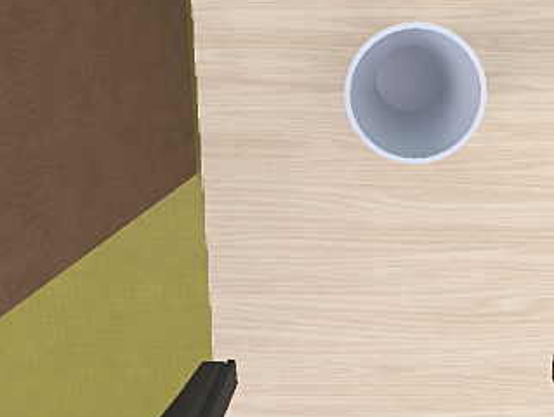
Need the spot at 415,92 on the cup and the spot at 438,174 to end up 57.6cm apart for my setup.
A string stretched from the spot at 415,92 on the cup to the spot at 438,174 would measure 6.5cm.
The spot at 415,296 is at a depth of 39.2cm.
